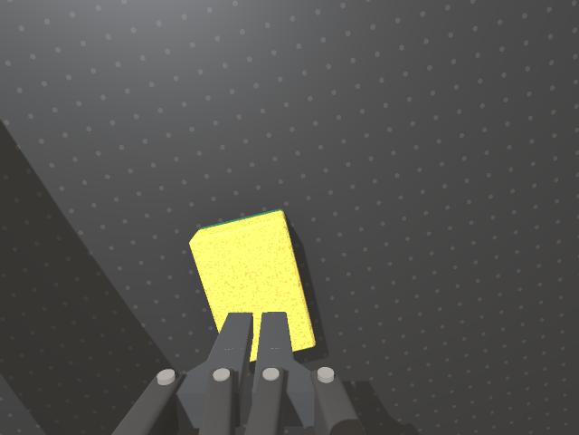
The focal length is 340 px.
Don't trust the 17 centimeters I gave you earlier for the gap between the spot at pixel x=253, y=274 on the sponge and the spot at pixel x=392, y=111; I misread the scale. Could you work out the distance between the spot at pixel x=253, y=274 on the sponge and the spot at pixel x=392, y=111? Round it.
~15 centimeters.
